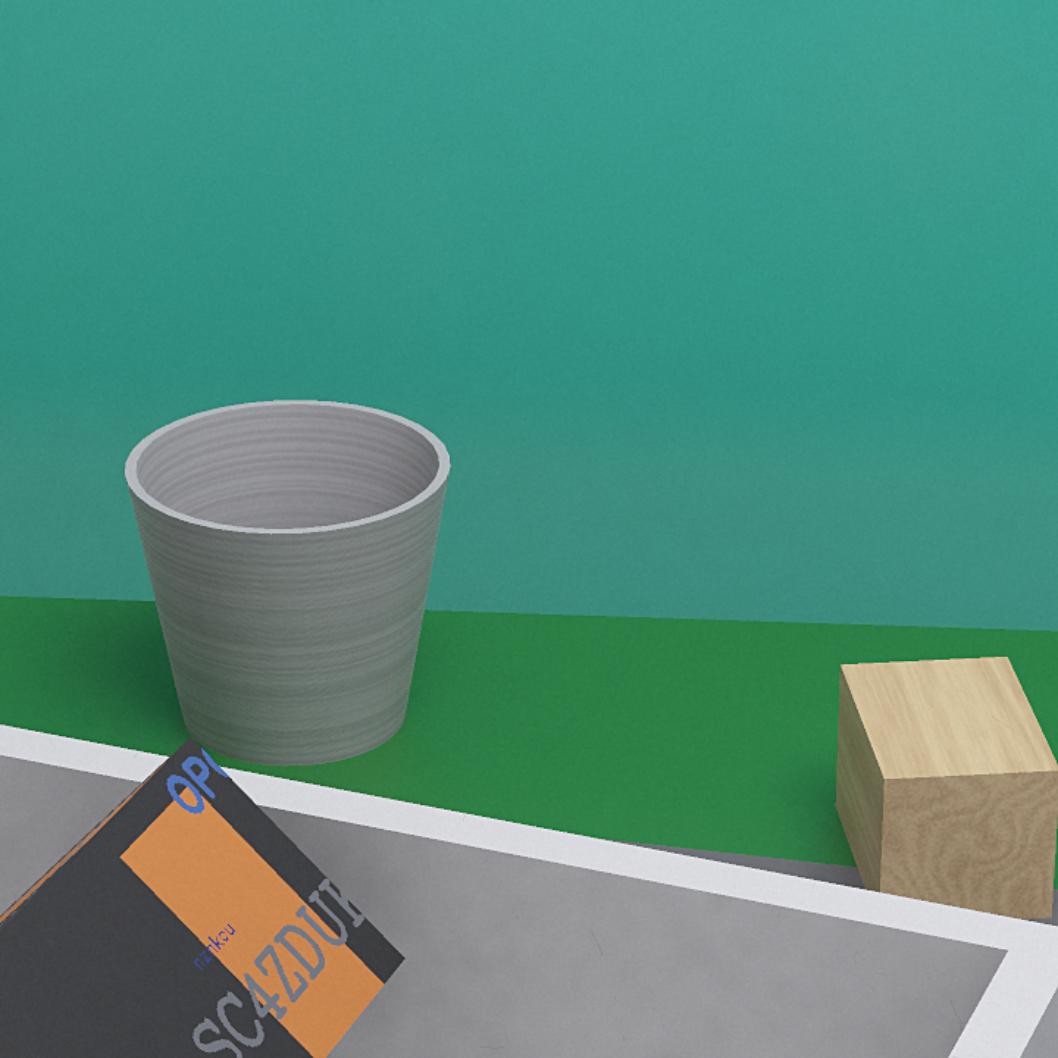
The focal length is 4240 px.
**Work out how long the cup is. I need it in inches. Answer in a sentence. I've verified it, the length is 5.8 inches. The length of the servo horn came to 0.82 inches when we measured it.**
The span of the cup along its longest direction is 5.8 inches.

